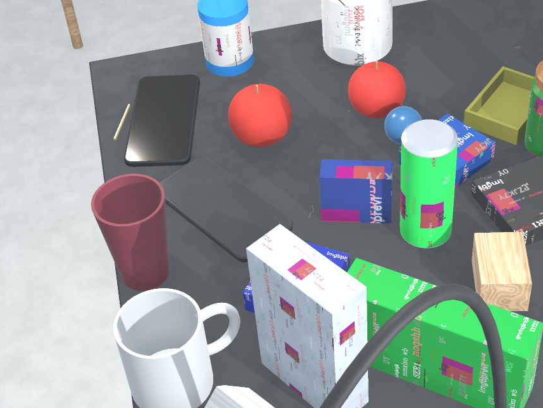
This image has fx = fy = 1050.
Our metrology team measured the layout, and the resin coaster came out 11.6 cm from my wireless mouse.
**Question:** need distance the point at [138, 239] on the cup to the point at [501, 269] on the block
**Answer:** 34.5 cm

